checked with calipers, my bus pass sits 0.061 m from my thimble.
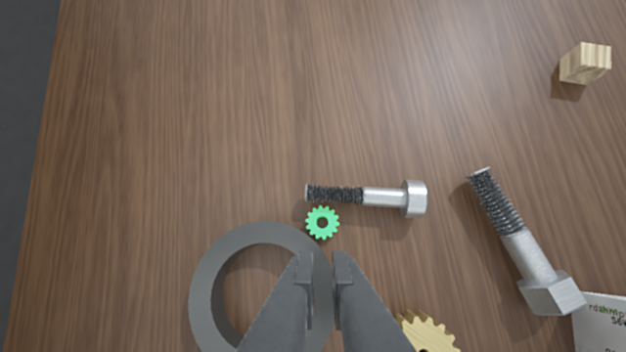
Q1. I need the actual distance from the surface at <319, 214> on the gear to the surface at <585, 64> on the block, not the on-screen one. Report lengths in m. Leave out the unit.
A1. 0.259

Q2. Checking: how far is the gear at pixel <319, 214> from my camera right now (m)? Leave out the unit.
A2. 0.224

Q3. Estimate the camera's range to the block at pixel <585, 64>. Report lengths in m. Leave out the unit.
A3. 0.23

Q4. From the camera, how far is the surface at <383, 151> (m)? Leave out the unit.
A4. 0.245

